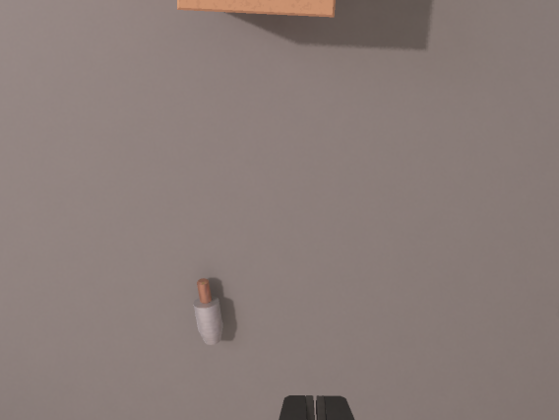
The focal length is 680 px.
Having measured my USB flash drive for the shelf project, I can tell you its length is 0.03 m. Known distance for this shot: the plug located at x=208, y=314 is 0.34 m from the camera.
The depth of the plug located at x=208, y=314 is 0.34 m.
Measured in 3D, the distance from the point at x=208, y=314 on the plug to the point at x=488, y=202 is 0.149 m.
